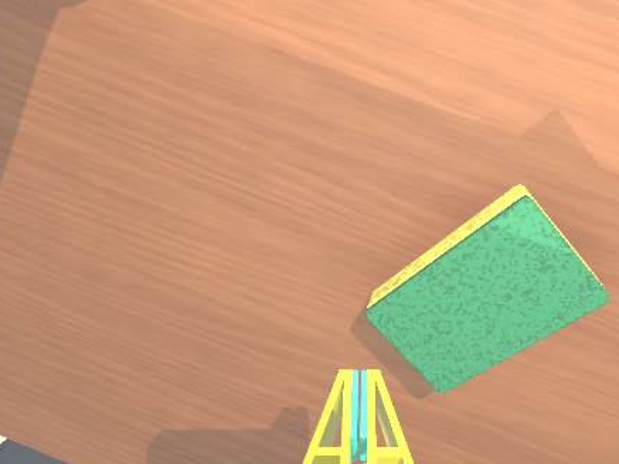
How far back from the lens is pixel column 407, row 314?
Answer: approx. 21.4 centimetres
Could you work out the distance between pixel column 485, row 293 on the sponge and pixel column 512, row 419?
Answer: approx. 10.8 centimetres
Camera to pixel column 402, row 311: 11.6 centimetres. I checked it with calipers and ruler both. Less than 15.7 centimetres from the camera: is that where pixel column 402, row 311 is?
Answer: yep
